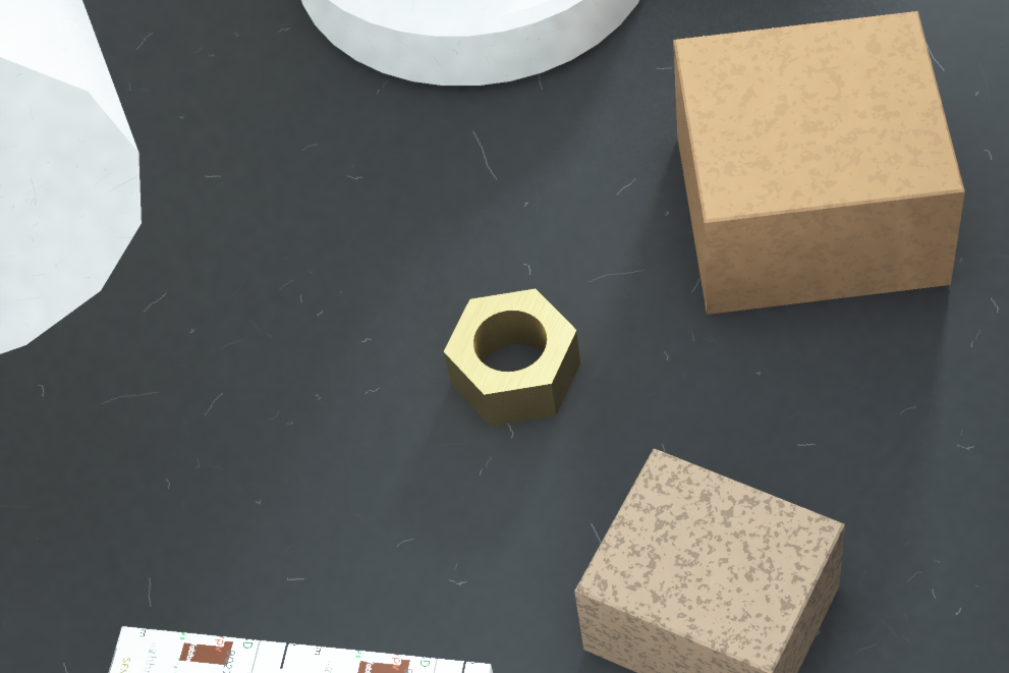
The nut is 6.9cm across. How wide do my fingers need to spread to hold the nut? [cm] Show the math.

True size: about 6.9 cm (from the question)
So the width is 6.9 cm.
